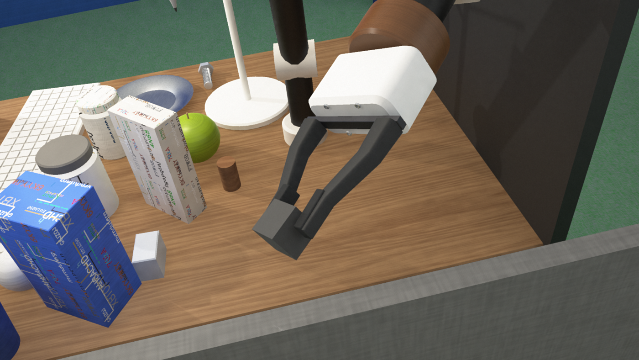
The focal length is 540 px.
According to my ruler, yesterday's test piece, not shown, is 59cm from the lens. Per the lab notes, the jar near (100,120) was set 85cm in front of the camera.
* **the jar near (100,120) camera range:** 85cm
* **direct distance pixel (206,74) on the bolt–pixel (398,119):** 74cm
